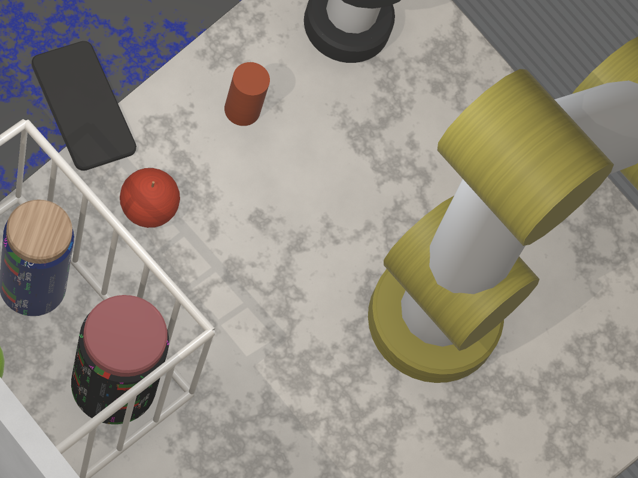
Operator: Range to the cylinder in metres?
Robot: 2.36
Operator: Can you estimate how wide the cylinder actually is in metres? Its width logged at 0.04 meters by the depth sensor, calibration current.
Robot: 0.04
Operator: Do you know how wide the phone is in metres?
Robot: 0.07
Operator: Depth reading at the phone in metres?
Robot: 2.51
